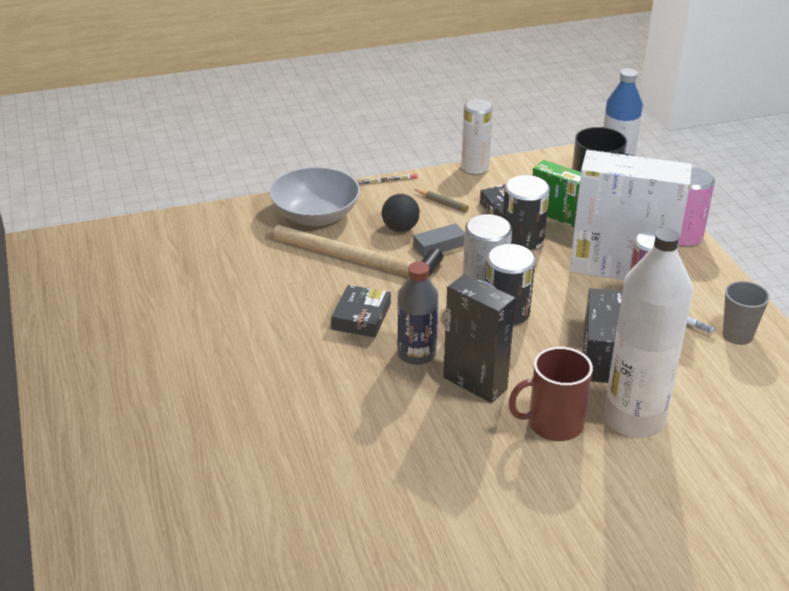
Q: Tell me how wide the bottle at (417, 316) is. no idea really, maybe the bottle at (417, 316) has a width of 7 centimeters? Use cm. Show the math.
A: Depth ≈ 169.3 cm
Edge pixels: (397, 312), (437, 312)
Size in the image = 437 − 397 = 40 px
Focal length ≈ 1170 px
Physical size = depth × size in the image / focal length = 169.3 × 40 / 1170 = 5.8 cm
